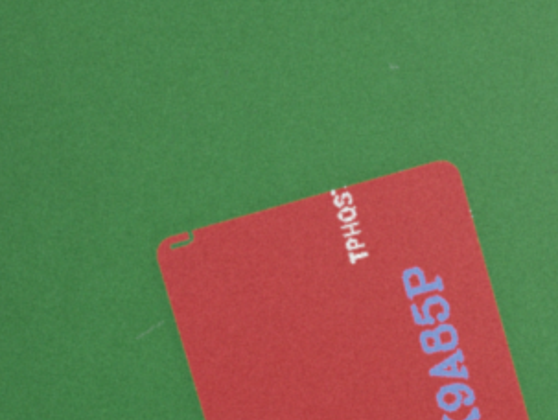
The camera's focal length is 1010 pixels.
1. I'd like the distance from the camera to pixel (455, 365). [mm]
169
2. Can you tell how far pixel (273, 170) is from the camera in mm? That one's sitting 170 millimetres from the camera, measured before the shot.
170
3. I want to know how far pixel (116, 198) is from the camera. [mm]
175
